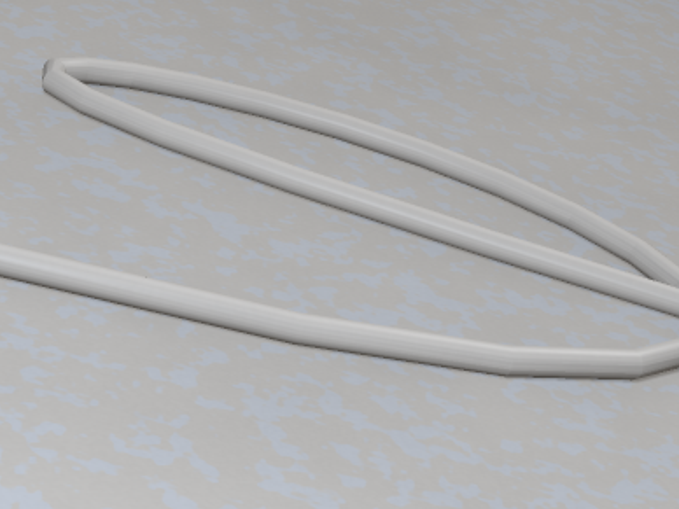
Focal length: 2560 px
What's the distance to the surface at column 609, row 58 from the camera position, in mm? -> approximately 484 mm
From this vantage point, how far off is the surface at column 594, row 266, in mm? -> approximately 371 mm
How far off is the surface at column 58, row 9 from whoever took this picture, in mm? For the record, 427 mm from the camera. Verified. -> 427 mm
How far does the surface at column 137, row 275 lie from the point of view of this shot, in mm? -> approximately 327 mm
